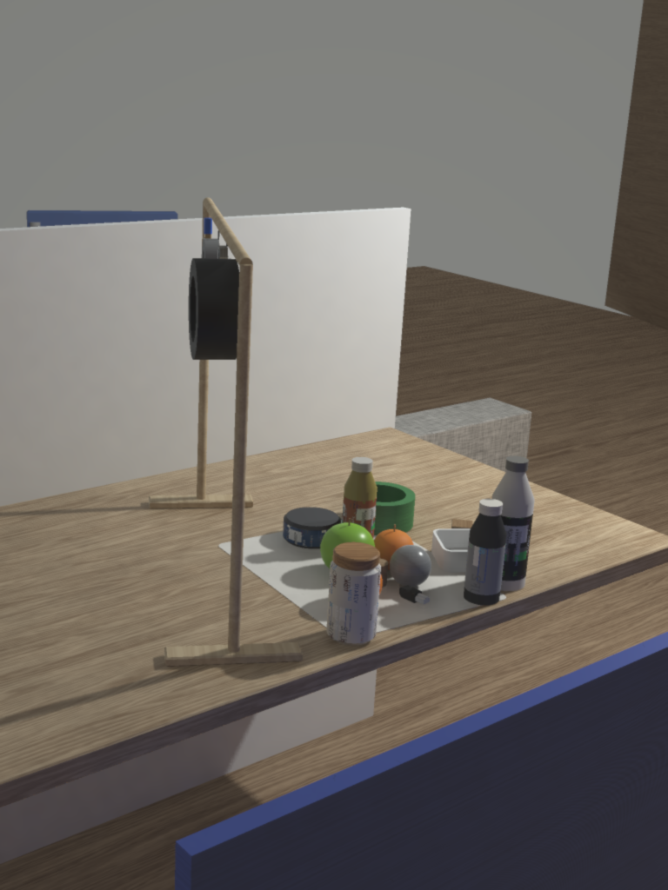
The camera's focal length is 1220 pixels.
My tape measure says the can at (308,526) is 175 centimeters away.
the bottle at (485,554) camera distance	159 centimeters
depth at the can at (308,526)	175 centimeters
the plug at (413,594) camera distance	160 centimeters
